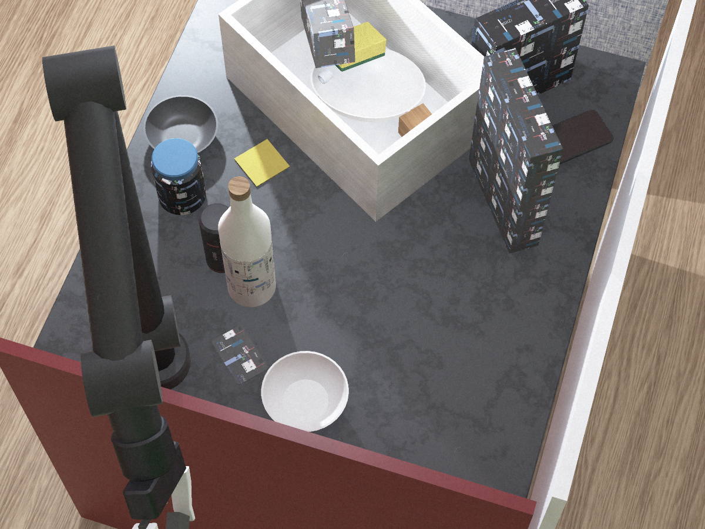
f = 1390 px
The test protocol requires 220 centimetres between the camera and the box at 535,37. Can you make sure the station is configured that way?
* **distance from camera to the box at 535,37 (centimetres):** 218
